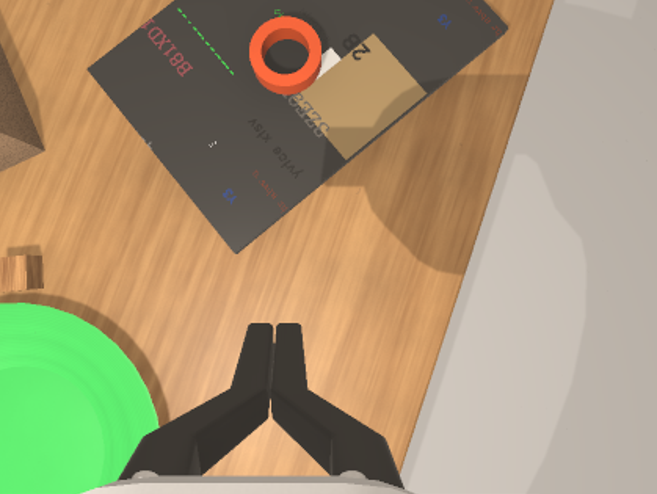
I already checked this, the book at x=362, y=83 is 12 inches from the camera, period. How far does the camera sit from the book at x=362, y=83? 12 inches
